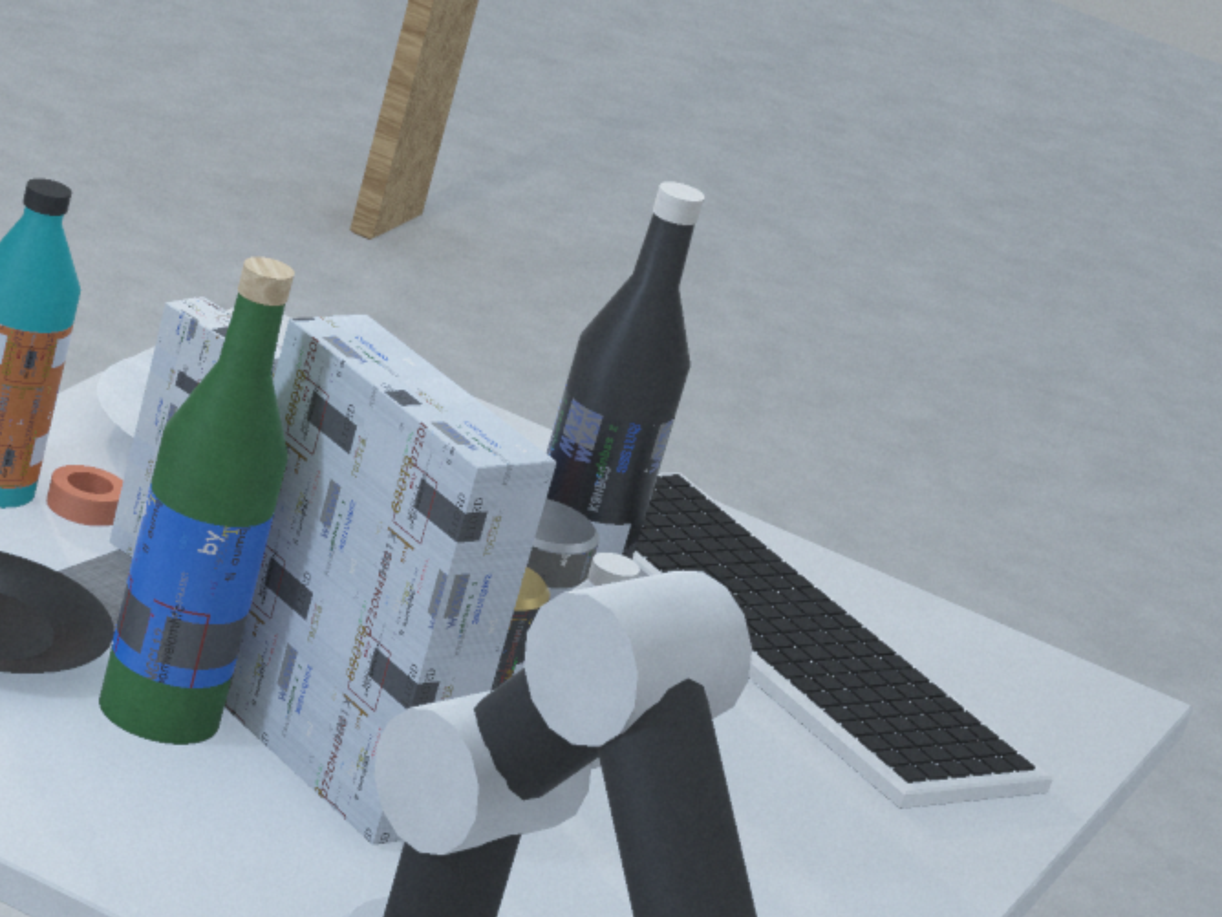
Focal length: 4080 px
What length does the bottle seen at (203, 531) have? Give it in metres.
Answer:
Roughly 0.31 m.
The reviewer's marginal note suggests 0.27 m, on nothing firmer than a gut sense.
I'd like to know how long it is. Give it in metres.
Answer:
close to 0.31 m
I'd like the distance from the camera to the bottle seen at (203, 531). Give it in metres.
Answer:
Roughly 2.41 m from the viewpoint.
